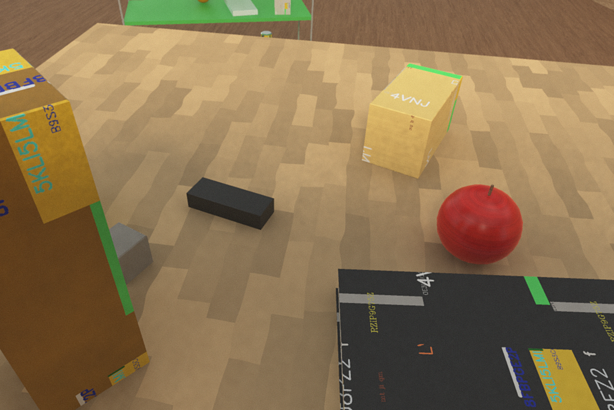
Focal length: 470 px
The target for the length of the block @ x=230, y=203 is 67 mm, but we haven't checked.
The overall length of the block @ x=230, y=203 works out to 85 mm.
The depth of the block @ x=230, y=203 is 453 mm.
